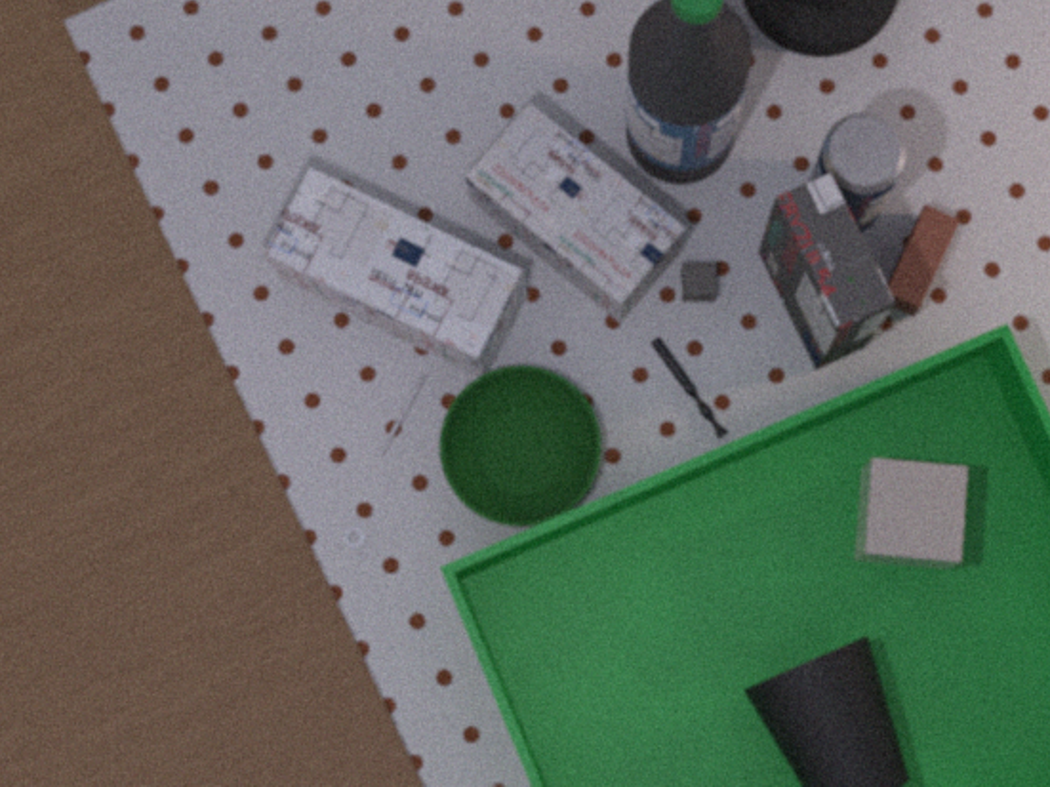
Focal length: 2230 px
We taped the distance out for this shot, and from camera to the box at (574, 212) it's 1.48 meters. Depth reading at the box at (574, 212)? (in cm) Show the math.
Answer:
Depth = 148.0 cm (your figure)
Answer: 148.0 cm
